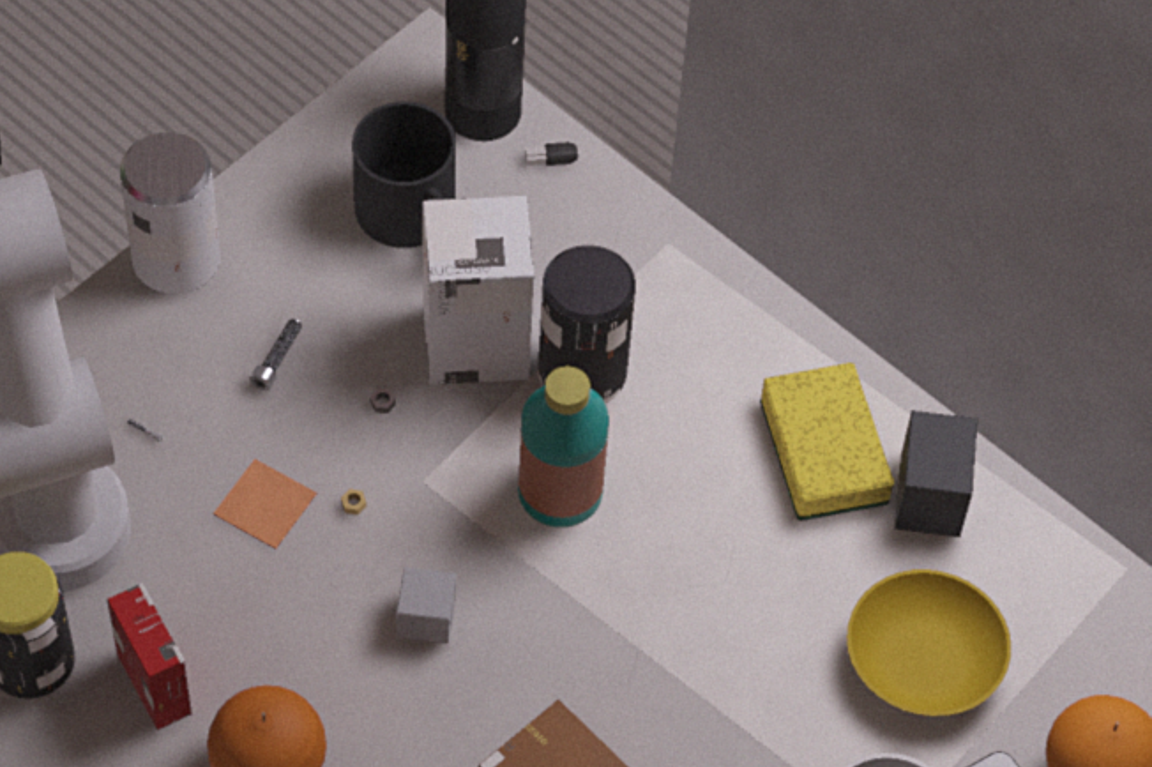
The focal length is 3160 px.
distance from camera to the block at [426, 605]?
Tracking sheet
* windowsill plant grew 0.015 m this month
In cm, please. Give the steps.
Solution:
Physical size: about 3.9 cm
Edges: (397, 601), (453, 608)
Size in the image = sqrt((453 - 397)^2 + (608 - 601)^2) = 56 px
Distance from the camera = focal length * physical size / size in the image = 3160 * 3.9 / 56 = 220.1 cm
